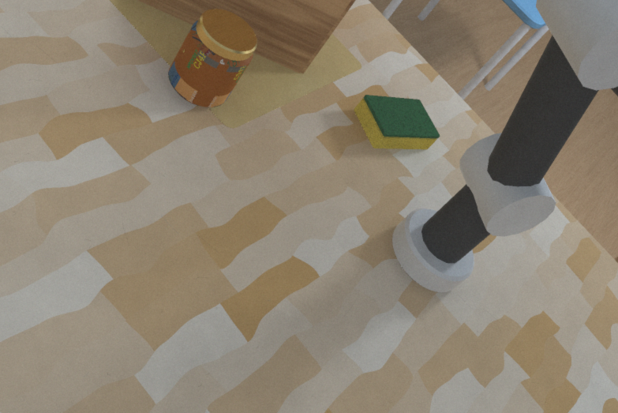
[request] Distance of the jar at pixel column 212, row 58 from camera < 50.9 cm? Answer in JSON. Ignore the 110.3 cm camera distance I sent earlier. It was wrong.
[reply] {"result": false}
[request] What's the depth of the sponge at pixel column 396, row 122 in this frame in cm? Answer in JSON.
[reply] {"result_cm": 98.2}
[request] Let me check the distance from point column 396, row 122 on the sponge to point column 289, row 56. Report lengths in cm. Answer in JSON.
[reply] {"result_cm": 17.3}
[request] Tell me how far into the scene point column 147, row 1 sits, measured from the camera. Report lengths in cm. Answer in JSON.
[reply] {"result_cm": 91.1}
